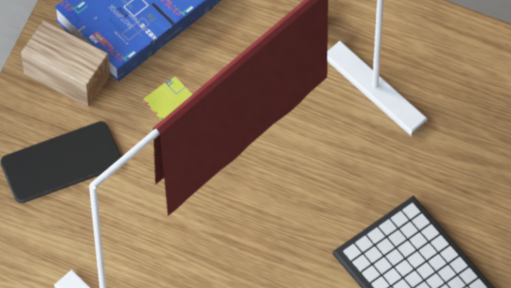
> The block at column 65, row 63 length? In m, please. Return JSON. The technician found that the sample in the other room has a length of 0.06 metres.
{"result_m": 0.11}
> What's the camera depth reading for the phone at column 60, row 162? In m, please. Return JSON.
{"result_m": 4.27}
